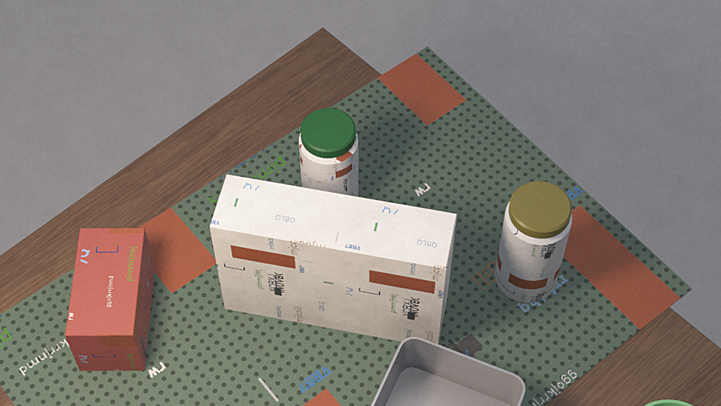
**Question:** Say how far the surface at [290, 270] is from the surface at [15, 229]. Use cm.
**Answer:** Roughly 124 centimeters.

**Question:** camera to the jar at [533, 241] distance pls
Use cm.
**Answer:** Roughly 120.3 centimeters.

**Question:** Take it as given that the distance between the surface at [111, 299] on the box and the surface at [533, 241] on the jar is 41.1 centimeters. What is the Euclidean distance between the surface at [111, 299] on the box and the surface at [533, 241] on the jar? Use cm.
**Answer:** 41.1 centimeters.

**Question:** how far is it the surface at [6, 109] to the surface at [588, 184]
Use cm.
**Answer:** Roughly 113.6 centimeters.

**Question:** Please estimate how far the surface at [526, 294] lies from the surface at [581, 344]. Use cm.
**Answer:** Roughly 7.5 centimeters.

